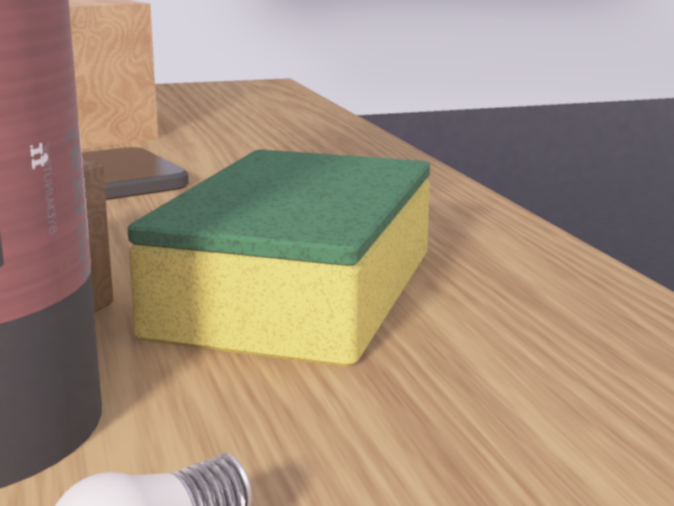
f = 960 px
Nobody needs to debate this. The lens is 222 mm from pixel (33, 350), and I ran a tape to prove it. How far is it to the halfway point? 111 mm.
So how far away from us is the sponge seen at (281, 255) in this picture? Around 279 mm.
